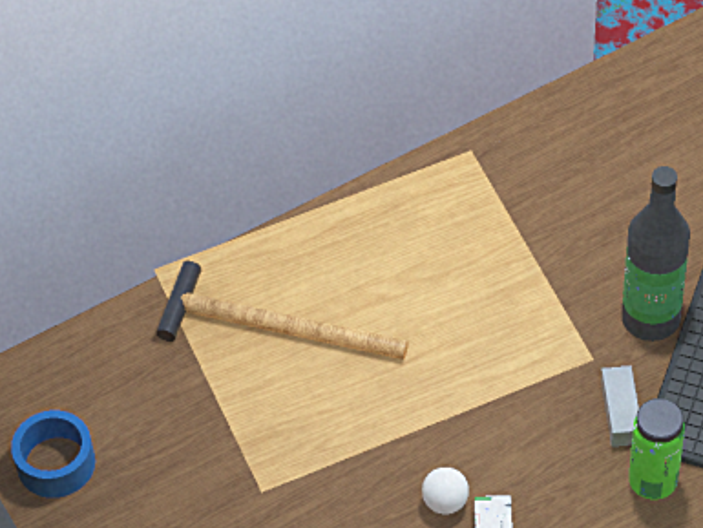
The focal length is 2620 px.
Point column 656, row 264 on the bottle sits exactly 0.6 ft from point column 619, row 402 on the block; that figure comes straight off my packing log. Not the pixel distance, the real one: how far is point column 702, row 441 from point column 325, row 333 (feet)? Straight line: 1.6 ft.
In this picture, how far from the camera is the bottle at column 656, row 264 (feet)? That's 10.4 ft.
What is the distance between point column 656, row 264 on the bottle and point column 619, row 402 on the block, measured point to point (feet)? It comes to 0.6 ft.
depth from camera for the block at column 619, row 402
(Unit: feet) Depth: 10.6 ft.
